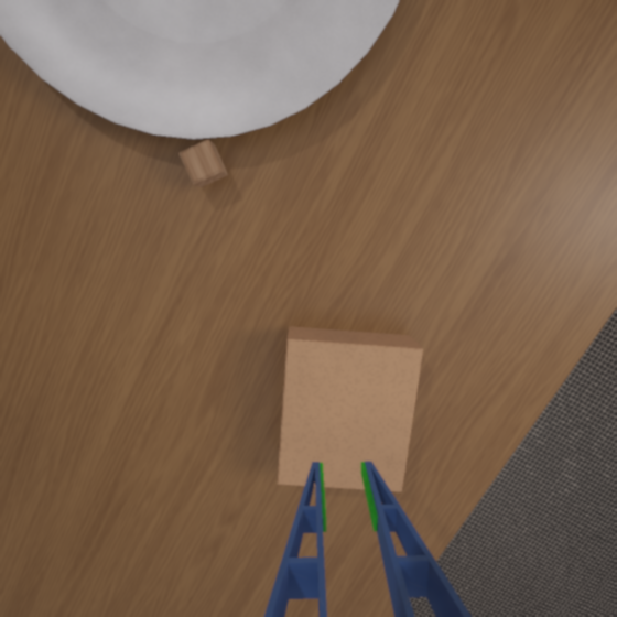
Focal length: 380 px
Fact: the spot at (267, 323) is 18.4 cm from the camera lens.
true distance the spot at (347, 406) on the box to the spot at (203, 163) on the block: 12 cm
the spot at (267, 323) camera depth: 18.4 cm
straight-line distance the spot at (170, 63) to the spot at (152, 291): 9.6 cm
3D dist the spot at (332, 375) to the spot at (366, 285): 4.6 cm
